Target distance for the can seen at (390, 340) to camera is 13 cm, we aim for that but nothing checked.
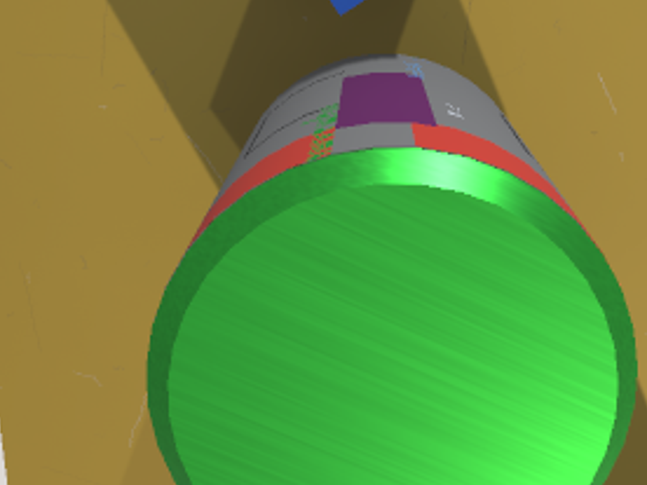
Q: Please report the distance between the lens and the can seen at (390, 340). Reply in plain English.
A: The depth of the can seen at (390, 340) is 13.8 cm.
